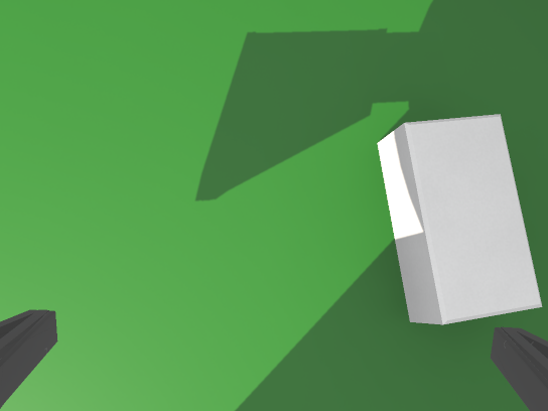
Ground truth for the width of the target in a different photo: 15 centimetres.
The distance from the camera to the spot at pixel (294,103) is 17.1 centimetres.
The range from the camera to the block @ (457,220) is 15 centimetres.
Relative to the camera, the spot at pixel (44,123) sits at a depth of 15.4 centimetres.
